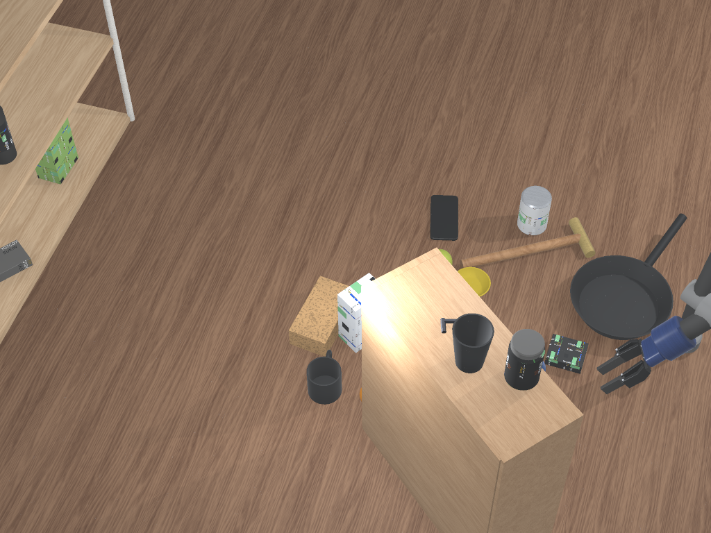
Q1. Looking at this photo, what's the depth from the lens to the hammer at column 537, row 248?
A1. 300 cm

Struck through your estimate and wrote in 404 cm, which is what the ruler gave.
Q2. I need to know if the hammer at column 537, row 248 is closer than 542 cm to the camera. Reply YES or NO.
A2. YES

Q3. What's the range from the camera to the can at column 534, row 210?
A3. 401 cm

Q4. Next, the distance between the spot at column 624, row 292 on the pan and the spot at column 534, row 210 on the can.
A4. 39 cm

